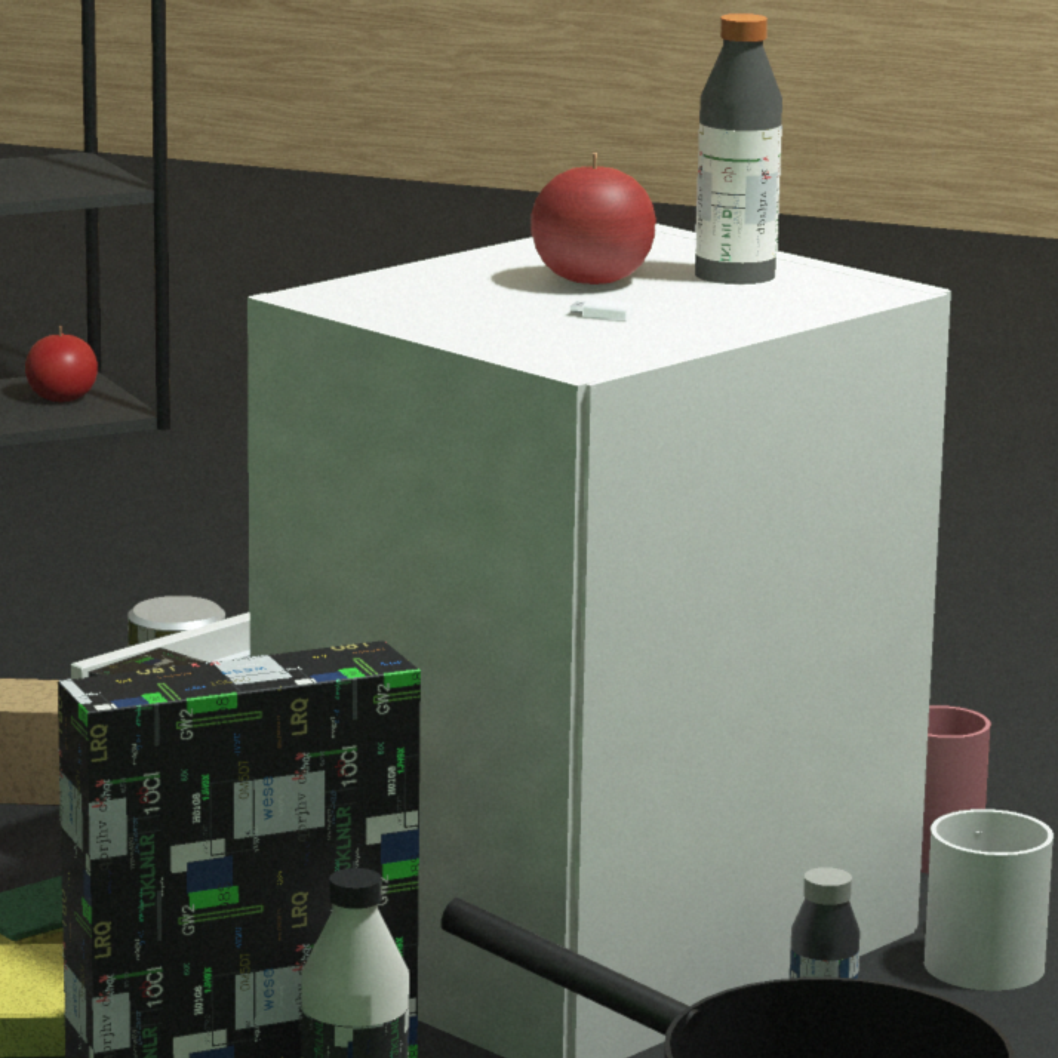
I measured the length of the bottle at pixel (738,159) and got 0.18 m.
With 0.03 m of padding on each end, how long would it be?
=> 0.24 m.
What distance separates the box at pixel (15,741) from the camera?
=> 2.9 m.
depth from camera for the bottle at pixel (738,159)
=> 2.56 m.
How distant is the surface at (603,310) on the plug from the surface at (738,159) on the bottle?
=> 0.16 m.
